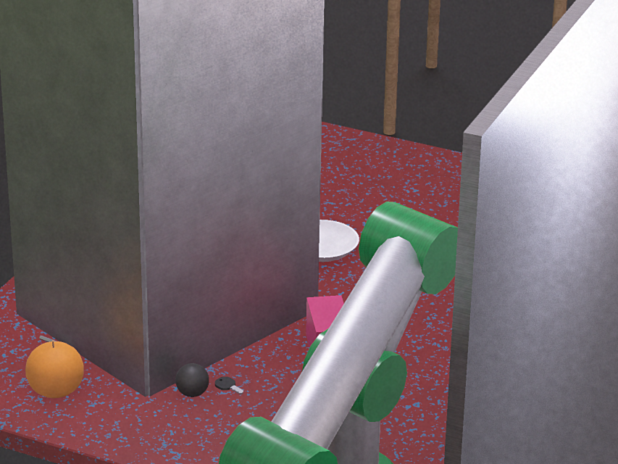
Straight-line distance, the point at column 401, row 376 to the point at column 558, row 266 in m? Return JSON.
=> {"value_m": 0.26}
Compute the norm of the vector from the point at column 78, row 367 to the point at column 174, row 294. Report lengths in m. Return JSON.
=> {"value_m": 0.16}
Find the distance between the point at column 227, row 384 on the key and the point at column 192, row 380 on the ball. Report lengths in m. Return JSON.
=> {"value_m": 0.06}
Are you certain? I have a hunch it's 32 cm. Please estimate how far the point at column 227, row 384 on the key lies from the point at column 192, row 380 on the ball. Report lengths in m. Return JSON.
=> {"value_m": 0.06}
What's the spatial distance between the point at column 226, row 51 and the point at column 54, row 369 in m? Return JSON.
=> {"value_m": 0.47}
